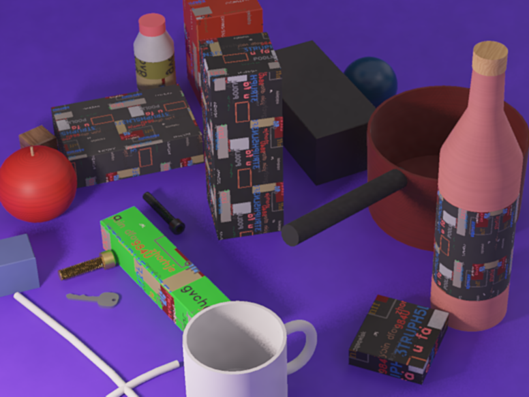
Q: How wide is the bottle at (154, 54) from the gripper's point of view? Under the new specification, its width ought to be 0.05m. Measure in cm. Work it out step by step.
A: Depth ~ 168.6 cm
Endpoints: (134, 53), (174, 49)
Apparent size = sqrt((174 - 134)**2 + (53 - 49)**2) = 40 px
Focal length ~ 1470 px
True size = depth * apparent size / focal length = 168.6 * 40 / 1470 = 4.6 cm
